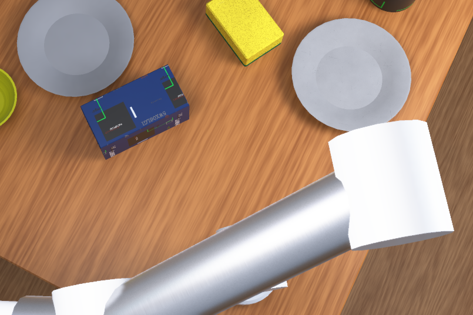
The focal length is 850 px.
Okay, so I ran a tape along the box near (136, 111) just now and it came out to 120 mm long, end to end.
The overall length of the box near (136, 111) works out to 120 mm.
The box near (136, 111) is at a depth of 1044 mm.
